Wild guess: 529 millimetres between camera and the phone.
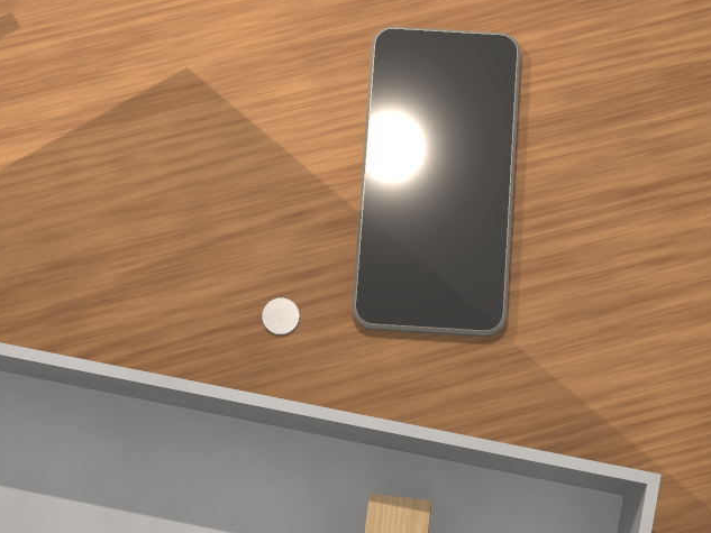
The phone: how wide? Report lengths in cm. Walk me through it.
Distance from the camera: about 65.9 cm
Endpoints: (362, 176), (512, 186)
Apparent span = sqrt((512 - 362)^2 + (186 - 176)^2) = 150 px
Focal length: about 1350 px
Real span = distance from the camera * apparent span / focal length = 65.9 * 150 / 1350 = 7.3 cm
